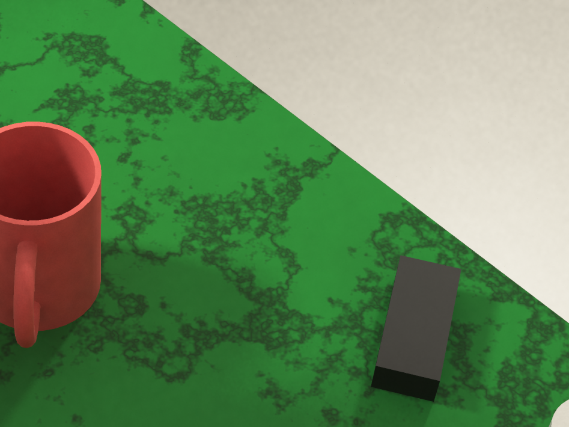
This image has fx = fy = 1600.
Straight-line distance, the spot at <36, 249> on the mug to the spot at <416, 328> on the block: 203 millimeters.
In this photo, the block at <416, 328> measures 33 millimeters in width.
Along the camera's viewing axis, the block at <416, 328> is 823 millimeters out.
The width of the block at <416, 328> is 33 millimeters.
